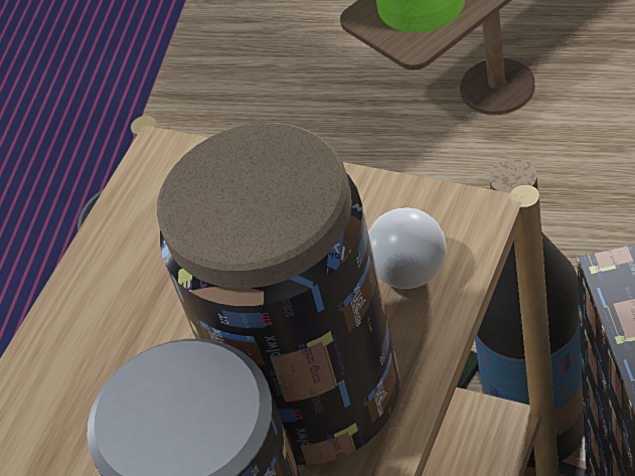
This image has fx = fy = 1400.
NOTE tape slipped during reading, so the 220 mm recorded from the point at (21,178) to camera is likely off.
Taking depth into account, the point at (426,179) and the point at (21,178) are 1699 mm apart.
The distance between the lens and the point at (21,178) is 2346 mm.
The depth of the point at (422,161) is 1320 mm.
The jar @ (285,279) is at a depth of 540 mm.
